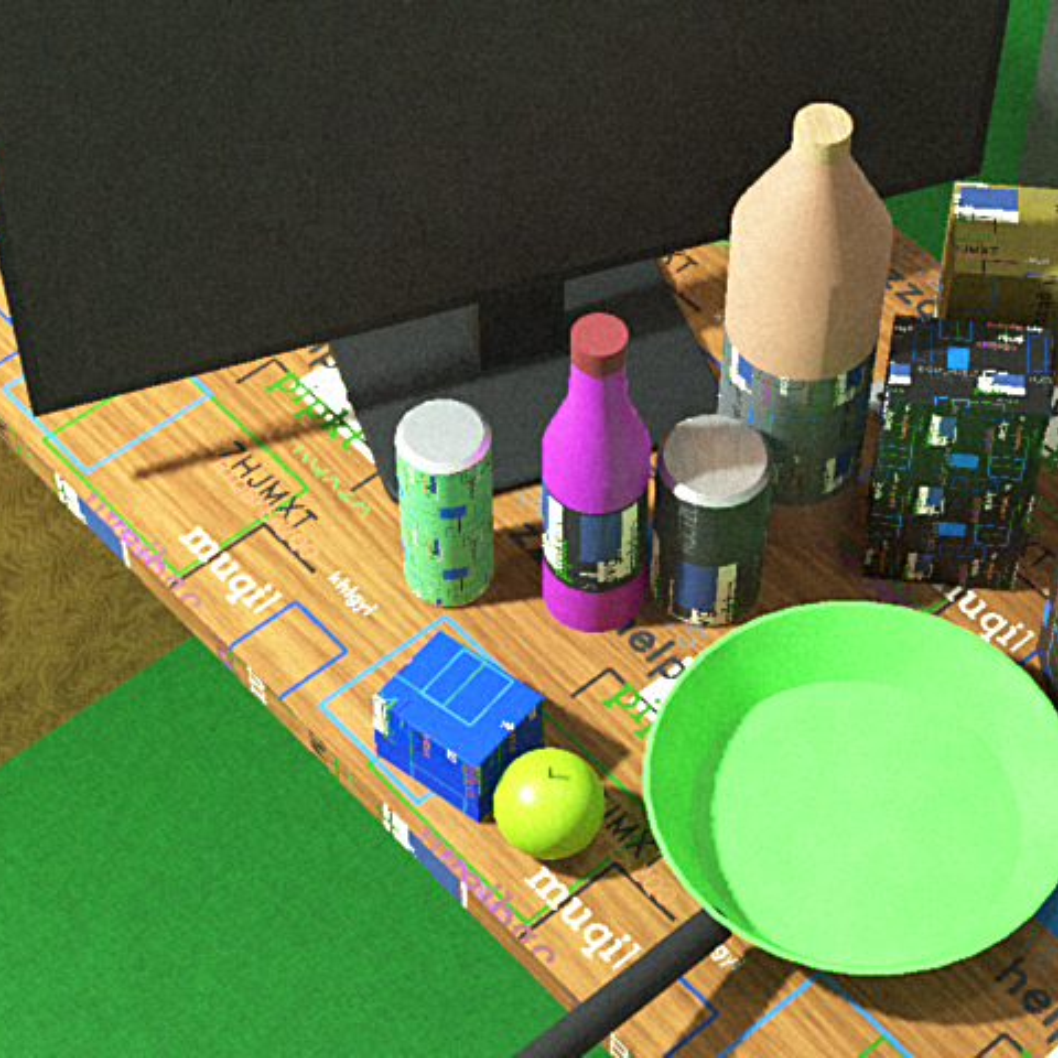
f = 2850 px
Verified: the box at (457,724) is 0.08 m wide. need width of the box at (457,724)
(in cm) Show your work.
Actual size: about 8.0 cm (your figure)
No estimate is needed, so the answer is 8.0 cm.
